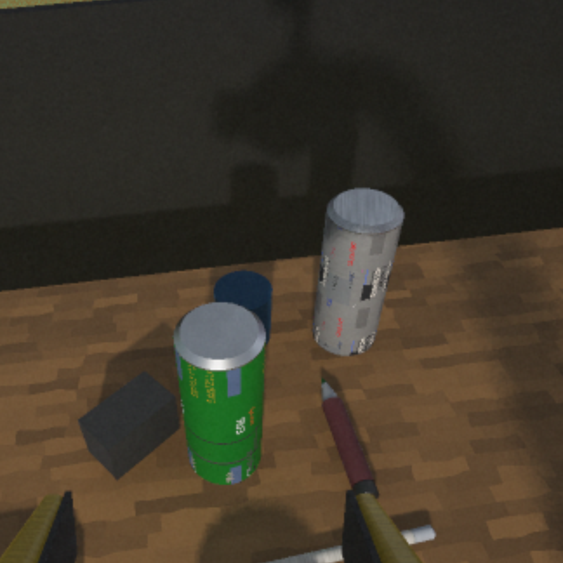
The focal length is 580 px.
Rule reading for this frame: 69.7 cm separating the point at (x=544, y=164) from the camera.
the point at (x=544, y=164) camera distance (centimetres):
69.7
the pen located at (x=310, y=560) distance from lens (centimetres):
25.4
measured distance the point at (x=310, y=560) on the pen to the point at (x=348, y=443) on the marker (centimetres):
6.2
